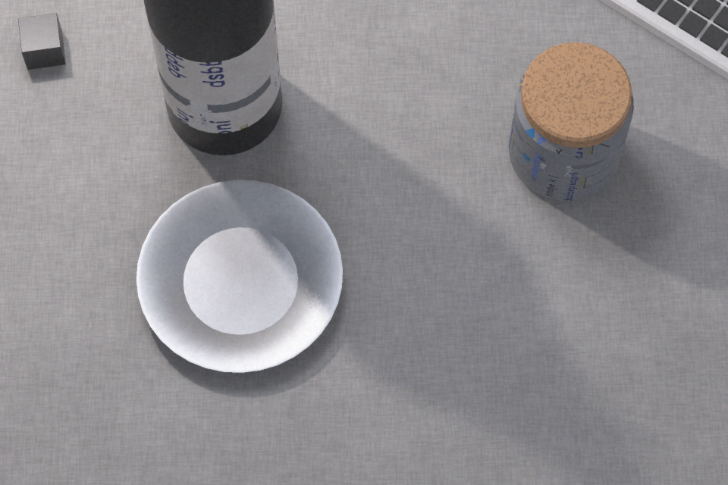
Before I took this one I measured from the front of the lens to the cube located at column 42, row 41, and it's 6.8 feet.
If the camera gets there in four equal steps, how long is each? That comes to 1.7 feet.
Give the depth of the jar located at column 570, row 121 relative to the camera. The depth is 6.3 feet.
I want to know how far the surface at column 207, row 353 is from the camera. Depth: 6.5 feet.
